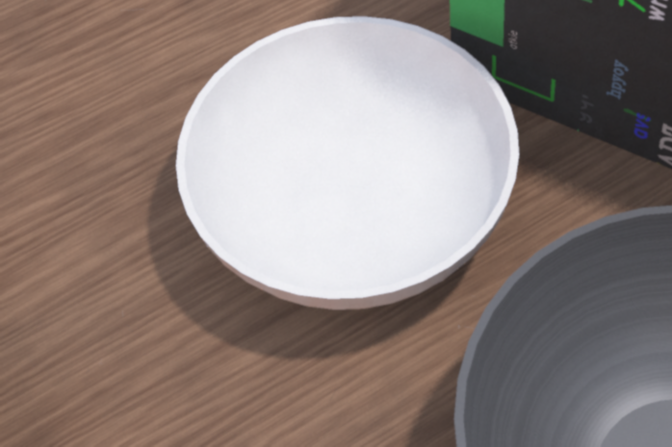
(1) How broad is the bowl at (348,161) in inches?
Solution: Close to 5.1 inches.
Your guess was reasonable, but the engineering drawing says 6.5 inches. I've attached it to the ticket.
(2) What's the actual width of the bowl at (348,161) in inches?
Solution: 6.5 inches wide.
